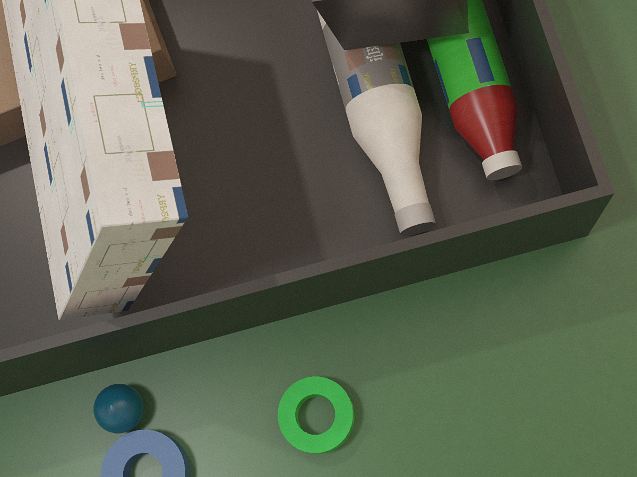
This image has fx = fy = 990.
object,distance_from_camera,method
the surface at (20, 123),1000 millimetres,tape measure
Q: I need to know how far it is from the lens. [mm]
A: 1000 millimetres
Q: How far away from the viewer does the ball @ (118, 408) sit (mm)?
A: about 905 millimetres
